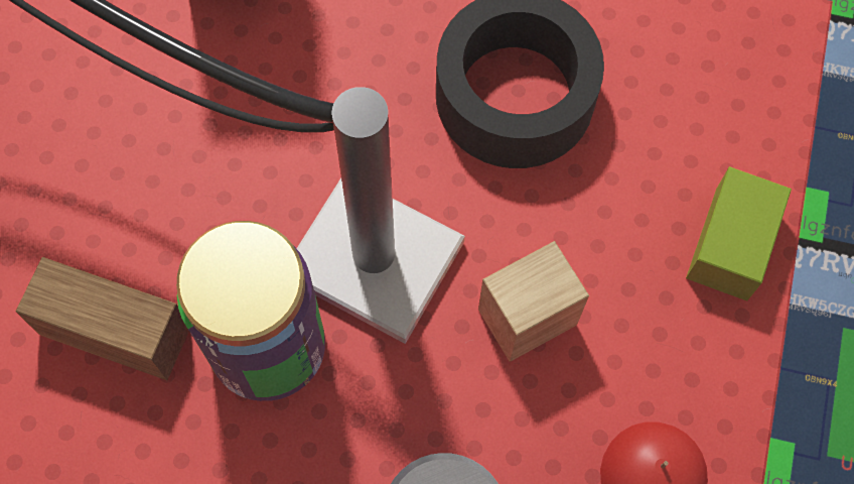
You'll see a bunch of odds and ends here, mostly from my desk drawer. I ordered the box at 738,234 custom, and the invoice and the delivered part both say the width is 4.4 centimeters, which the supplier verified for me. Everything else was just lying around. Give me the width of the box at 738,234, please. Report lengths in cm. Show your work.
Real size: about 4.4 cm, as given
So the width is 4.4 cm.
